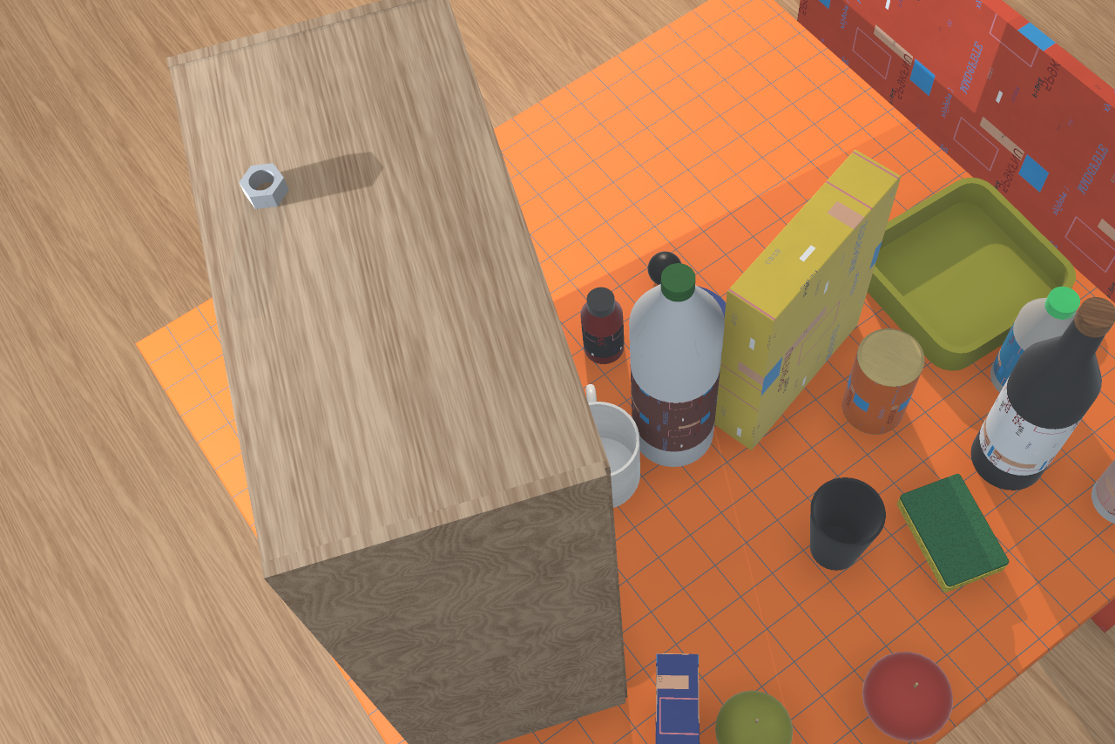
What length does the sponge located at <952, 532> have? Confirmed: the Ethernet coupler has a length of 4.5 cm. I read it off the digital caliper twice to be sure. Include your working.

Distance from the camera ≈ 124.5 cm
Edges: (927, 484), (978, 580)
Size in the image = √((978 - 927)² + (580 - 484)²) = 109 px
Focal length ≈ 1230 px
Physical size = distance from the camera · size in the image / focal length = 124.5 · 109 / 1230 = 11.0 cm
